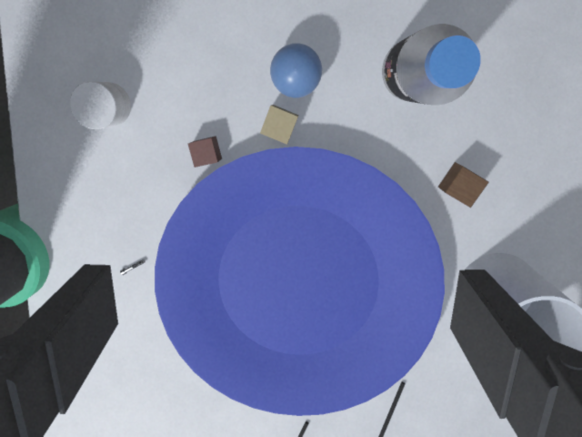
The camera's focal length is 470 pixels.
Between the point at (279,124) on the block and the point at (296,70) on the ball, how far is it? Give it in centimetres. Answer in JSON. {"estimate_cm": 4.8}
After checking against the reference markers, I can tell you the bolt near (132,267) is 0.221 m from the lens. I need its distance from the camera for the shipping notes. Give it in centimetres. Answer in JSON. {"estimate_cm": 22.1}
